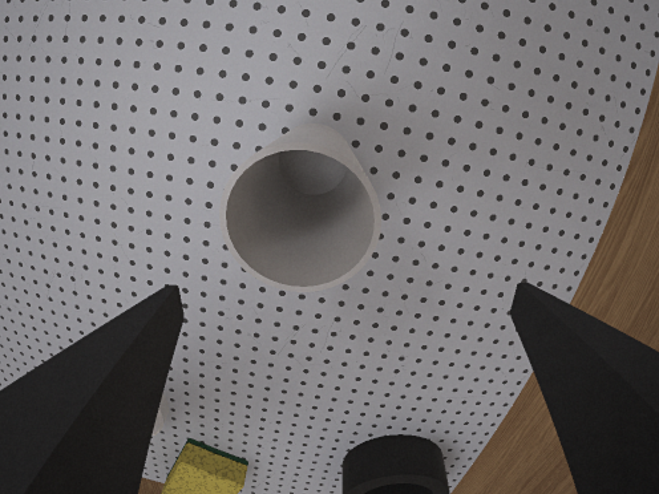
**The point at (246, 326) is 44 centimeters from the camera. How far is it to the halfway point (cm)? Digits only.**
22

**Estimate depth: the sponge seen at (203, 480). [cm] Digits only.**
51.1

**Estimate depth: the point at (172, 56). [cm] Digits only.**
31.8

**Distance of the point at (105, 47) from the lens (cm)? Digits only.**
31.2

